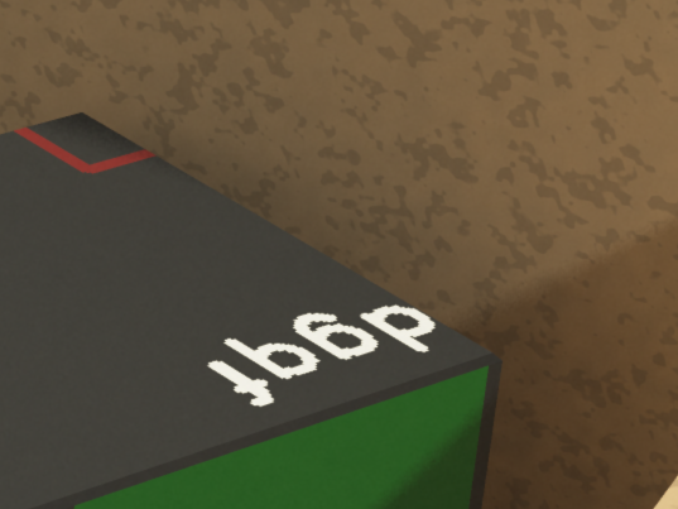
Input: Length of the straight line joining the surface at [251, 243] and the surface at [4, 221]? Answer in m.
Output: 0.027 metres
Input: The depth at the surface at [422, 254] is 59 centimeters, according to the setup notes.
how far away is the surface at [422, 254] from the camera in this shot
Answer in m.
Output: 0.59 metres
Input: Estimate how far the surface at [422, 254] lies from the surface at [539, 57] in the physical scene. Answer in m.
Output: 0.039 metres
